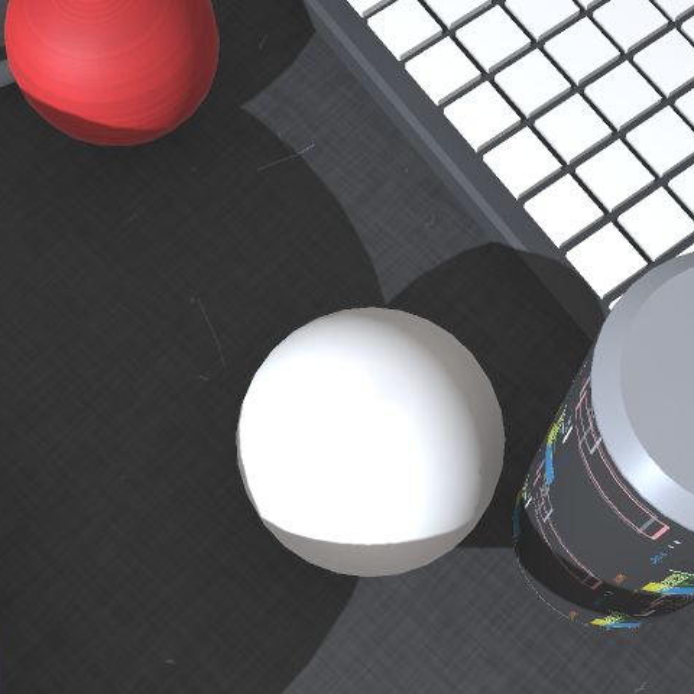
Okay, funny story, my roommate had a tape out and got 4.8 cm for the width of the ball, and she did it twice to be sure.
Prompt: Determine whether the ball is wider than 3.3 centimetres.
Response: yes

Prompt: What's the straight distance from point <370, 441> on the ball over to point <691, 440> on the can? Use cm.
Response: 6.6

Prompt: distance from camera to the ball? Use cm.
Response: 19.8

